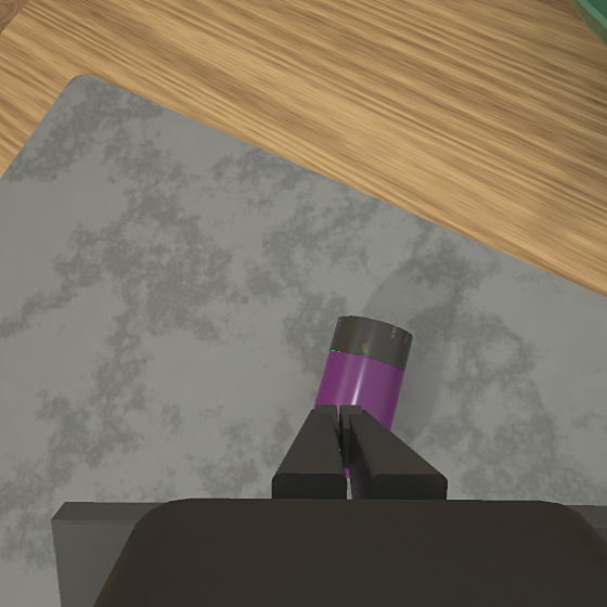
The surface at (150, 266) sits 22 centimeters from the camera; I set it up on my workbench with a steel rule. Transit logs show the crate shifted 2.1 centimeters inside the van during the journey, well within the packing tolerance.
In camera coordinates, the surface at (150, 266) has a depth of 22 centimeters.
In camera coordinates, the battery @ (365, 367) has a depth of 16.4 centimeters.
